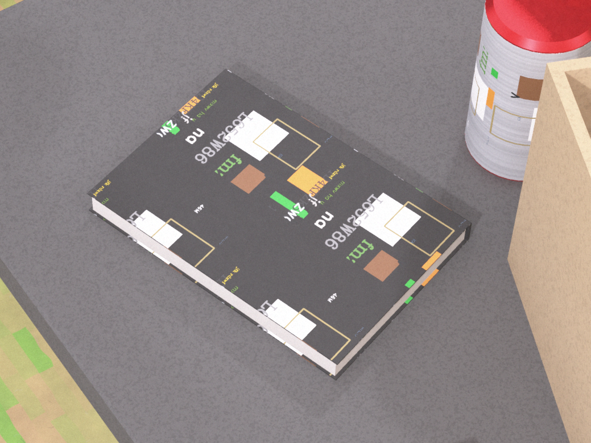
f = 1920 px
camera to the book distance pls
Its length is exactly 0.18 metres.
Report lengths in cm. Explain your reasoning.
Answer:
Real span ~ 18.0 cm (your figure)
Endpoints: (156, 131), (407, 304)
Span in the image = sqrt((407 - 156)**2 + (304 - 131)**2) = 305 px
Depth = focal length * real span / span in the image = 1920 * 18.0 / 305 = 113.3 cm
